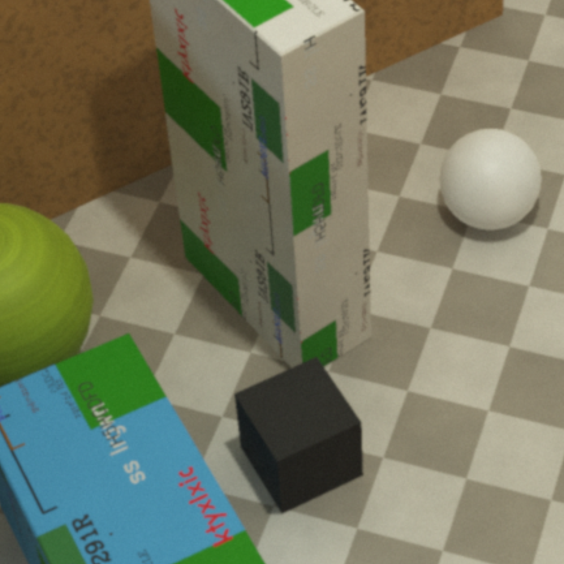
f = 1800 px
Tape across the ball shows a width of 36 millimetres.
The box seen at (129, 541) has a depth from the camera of 517 millimetres.
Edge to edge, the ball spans 36 millimetres.
